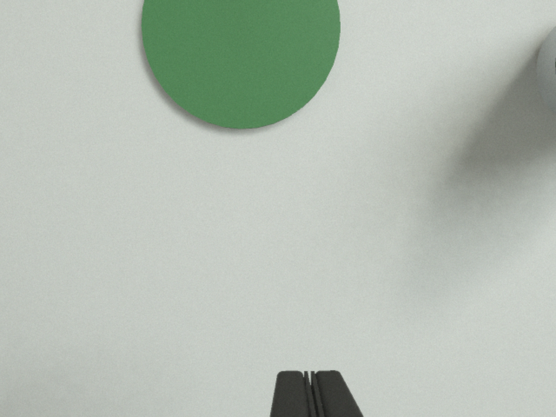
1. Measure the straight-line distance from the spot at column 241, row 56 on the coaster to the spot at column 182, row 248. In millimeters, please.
96 millimetres.
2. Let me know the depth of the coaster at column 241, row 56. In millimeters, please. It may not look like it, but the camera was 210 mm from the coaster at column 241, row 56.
210 millimetres.
